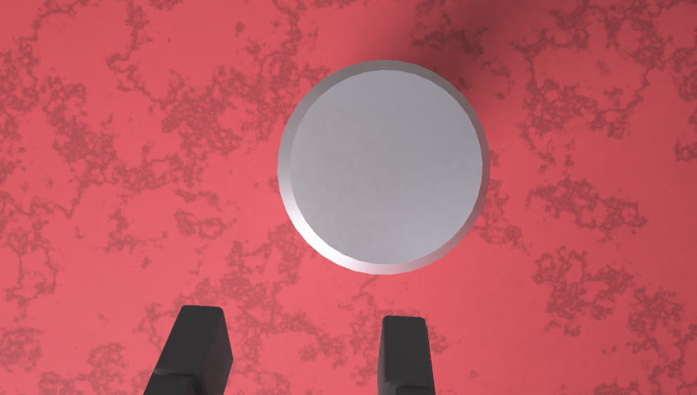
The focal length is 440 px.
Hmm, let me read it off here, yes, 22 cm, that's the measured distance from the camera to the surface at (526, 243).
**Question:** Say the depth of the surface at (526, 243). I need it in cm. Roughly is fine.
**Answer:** 22

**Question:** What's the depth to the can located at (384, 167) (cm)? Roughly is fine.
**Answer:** 11

